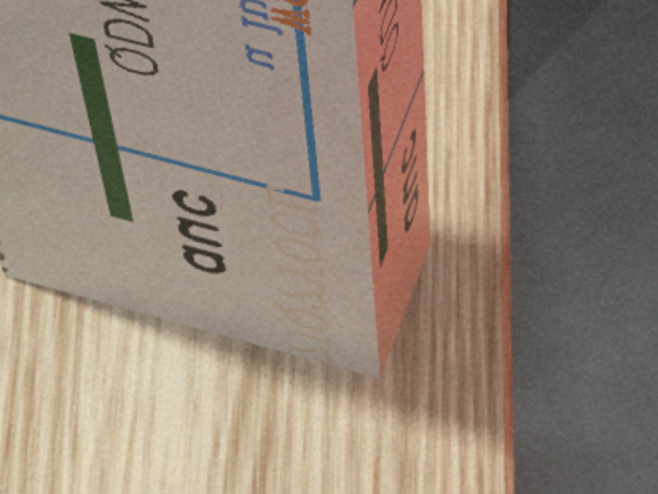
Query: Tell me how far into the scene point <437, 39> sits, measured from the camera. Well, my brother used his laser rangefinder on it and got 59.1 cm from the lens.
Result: 59.1 cm.
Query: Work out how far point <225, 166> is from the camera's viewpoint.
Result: 49.3 cm.
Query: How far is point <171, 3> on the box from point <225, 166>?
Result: 4.9 cm.
